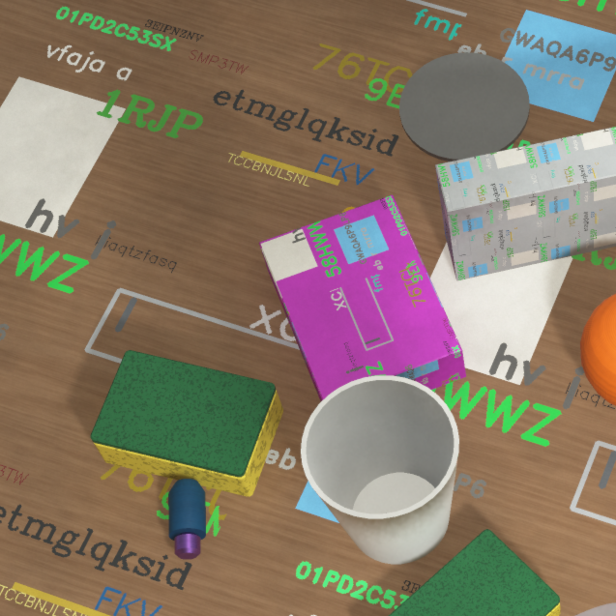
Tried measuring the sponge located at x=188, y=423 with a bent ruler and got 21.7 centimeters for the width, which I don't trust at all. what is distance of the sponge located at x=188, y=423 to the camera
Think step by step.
Actual size ~ 7.2 cm
Edges: (173, 478), (200, 367)
Apparent size = sqrt((200 - 173)**2 + (478 - 367)**2) = 114 px
Focal length ~ 1740 px
Depth = focal length * actual size / apparent size = 1740 * 7.2 / 114 = 109.9 cm
